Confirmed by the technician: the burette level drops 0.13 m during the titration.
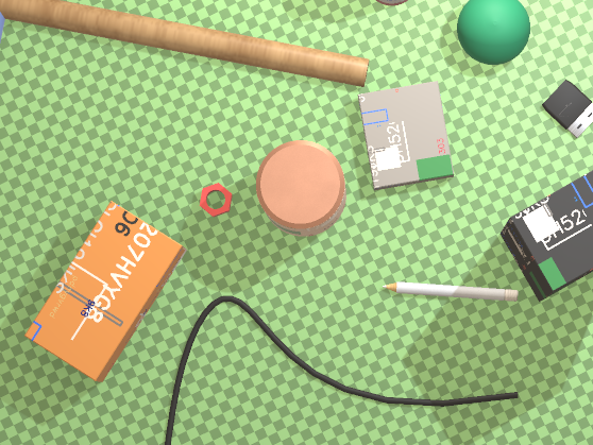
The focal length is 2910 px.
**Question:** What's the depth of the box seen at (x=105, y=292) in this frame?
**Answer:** The camera is separated from the box seen at (x=105, y=292) by 2.46 m.

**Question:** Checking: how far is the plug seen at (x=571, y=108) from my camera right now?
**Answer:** The camera is separated from the plug seen at (x=571, y=108) by 2.51 m.

